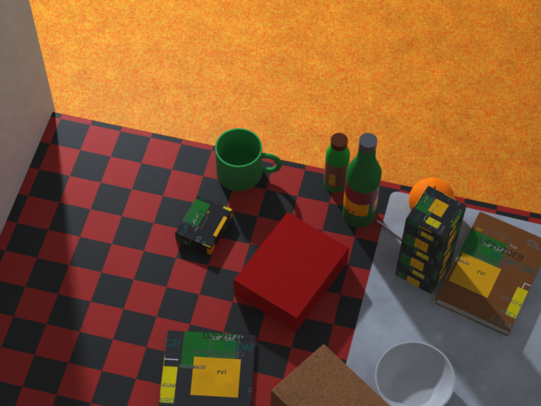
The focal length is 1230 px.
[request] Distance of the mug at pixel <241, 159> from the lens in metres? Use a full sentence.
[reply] Along the camera's viewing axis, the mug at pixel <241, 159> is 2.28 meters out.
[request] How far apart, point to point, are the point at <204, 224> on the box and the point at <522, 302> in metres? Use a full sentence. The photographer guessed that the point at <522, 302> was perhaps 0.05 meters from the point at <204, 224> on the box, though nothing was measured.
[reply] Taking depth into account, the point at <204, 224> on the box and the point at <522, 302> are 0.57 meters apart.
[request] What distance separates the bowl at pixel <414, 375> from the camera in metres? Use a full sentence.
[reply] The camera sees the bowl at pixel <414, 375> at a depth of 2.05 meters.
